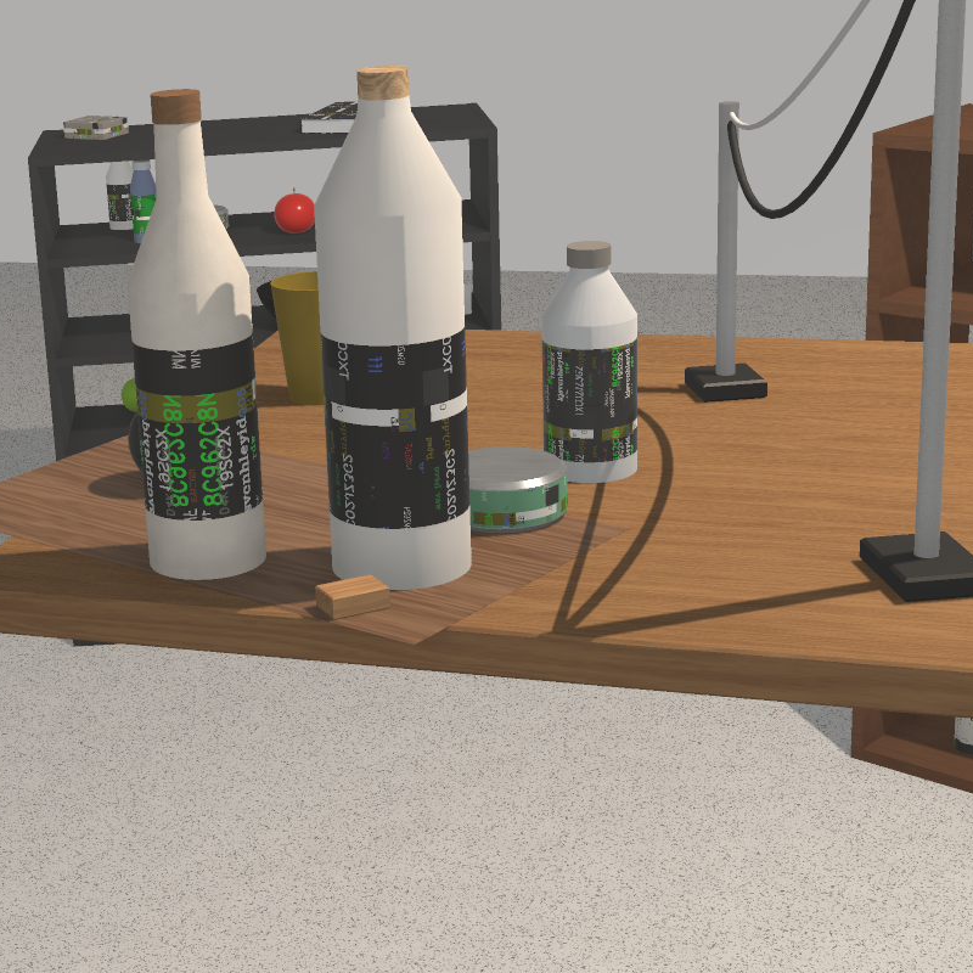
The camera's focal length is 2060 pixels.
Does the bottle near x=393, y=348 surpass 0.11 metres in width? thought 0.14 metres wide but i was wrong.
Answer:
no
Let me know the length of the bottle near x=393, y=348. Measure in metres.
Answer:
0.31 metres
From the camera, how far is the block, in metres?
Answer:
1.23 metres
